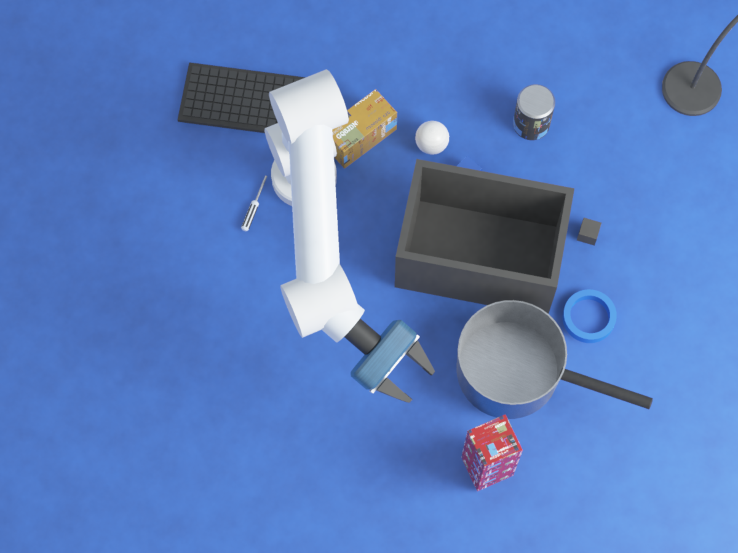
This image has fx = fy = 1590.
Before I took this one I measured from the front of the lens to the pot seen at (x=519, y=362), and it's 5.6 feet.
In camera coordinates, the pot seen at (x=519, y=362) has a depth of 5.6 feet.
